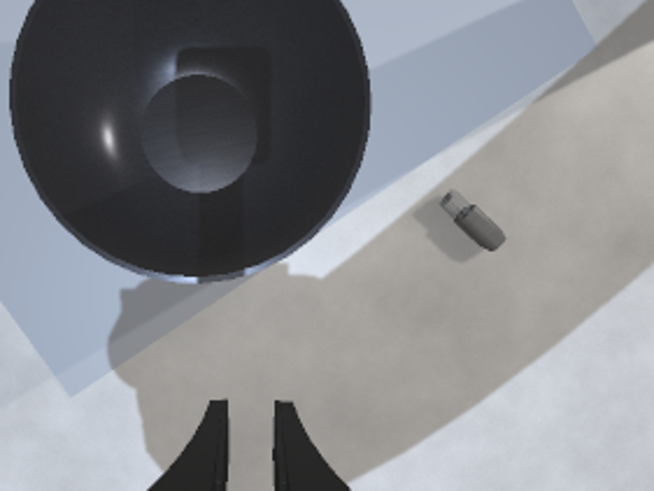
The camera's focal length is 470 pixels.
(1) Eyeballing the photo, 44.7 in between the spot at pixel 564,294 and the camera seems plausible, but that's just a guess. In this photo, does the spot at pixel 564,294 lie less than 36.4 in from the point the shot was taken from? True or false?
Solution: True
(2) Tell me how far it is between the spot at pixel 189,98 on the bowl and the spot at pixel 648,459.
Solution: 14.9 in
